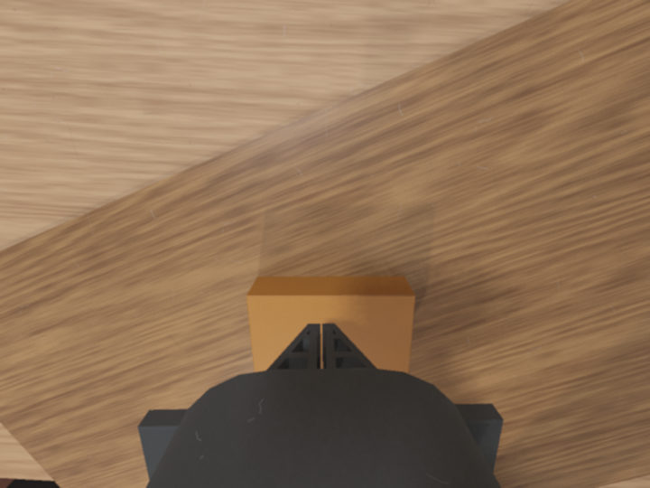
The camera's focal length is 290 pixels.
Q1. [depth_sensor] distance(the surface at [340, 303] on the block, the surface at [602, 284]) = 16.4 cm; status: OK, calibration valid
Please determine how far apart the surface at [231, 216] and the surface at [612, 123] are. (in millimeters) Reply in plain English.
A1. Straight line: 211 millimeters.

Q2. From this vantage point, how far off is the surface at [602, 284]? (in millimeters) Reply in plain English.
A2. 181 millimeters from the camera.

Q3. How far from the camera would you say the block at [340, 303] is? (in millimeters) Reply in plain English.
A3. 159 millimeters.

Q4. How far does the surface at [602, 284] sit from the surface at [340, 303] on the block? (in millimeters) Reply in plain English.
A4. From what you told me, 164 millimeters.

